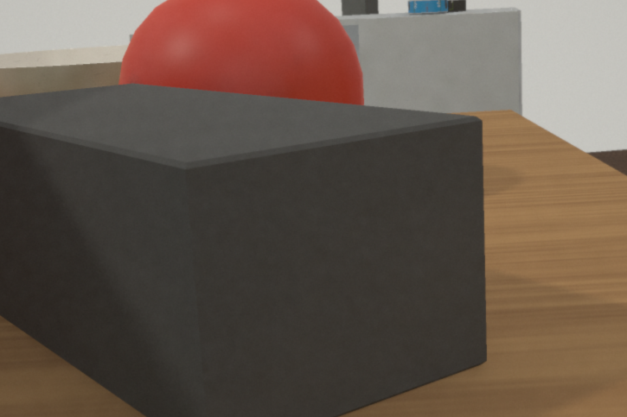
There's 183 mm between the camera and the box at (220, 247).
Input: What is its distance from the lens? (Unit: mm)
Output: 183
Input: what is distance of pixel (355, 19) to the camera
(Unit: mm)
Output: 2620
